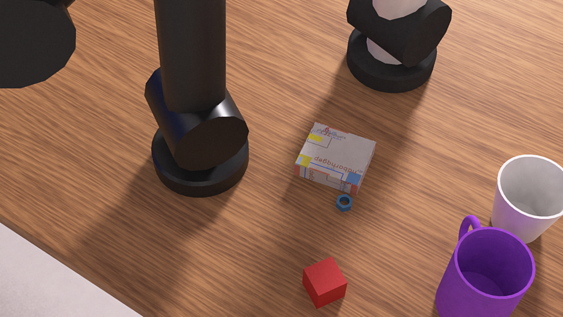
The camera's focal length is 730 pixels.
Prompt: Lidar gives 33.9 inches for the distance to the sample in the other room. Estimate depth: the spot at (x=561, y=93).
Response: About 41.5 inches.

